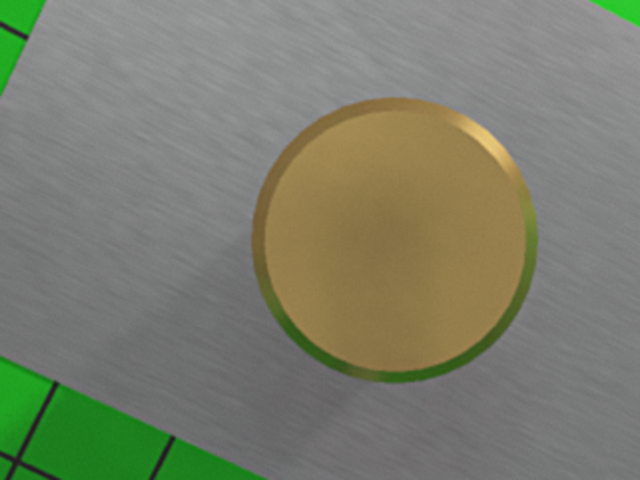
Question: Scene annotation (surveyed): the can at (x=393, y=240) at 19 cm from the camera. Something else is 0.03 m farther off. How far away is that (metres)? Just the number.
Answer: 0.22

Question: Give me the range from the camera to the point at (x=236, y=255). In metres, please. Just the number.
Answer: 0.304

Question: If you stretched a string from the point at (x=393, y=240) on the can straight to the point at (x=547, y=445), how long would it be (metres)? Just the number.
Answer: 0.154

